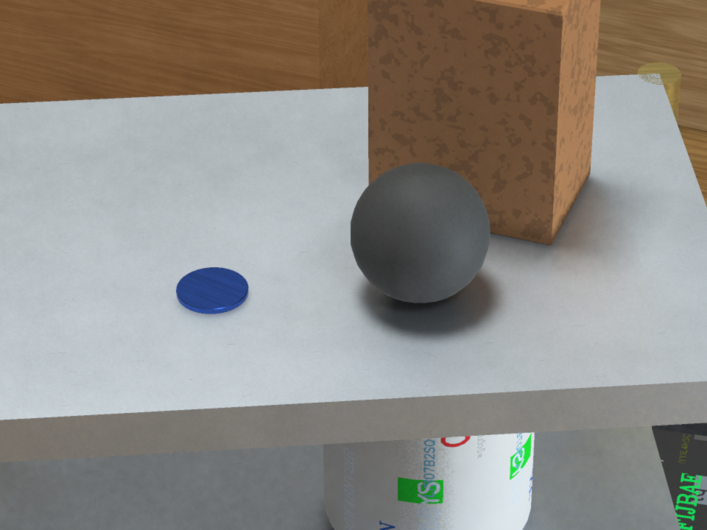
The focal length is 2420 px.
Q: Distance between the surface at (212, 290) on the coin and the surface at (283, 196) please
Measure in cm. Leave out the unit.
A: 5.9
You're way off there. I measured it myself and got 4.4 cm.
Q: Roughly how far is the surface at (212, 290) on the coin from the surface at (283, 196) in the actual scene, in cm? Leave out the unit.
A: 4.4
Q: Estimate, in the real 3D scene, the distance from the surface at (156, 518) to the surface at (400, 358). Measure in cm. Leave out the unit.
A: 13.3
